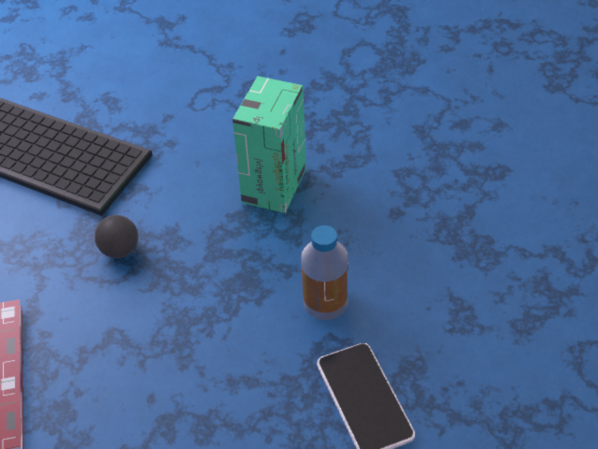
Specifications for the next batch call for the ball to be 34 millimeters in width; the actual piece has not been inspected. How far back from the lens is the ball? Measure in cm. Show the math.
Physical span: about 5.5 cm
Opposite edges: (94, 236), (137, 236)
Apparent span = 137 - 94 = 43 px
Focal length: about 990 px
Distance from the camera = focal length * physical span / apparent span = 990 * 5.5 / 43 = 126.6 cm
